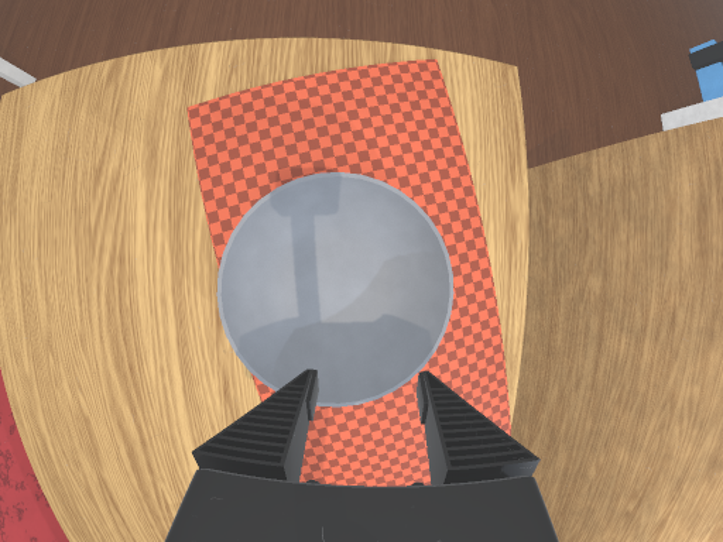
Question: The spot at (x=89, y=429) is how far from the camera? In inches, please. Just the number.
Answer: 9.6

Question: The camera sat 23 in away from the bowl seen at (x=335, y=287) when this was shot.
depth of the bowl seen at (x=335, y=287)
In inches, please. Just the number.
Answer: 23

